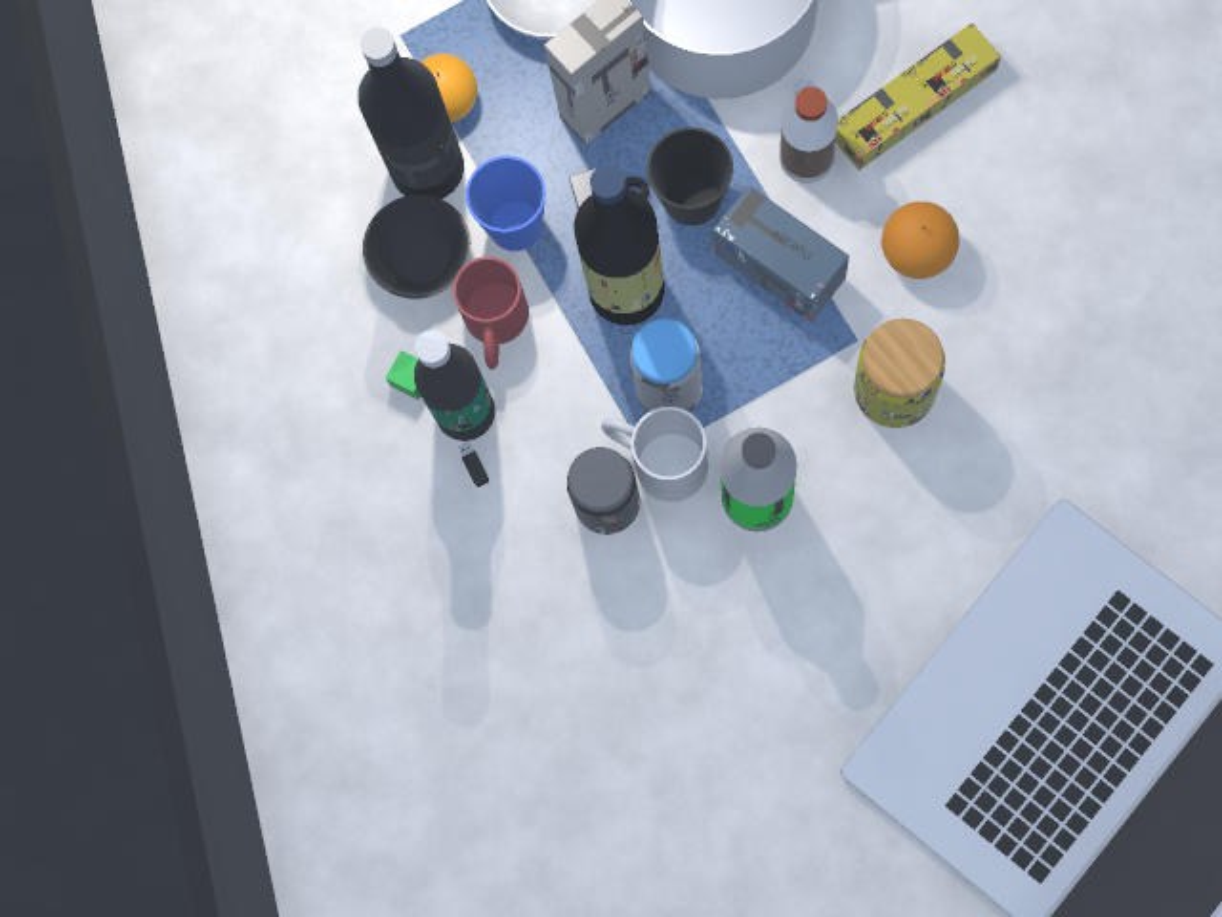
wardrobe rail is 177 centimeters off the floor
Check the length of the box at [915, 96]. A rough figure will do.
18 centimeters

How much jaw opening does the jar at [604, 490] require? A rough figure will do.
6 centimeters

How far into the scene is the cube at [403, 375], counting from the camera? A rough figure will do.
205 centimeters

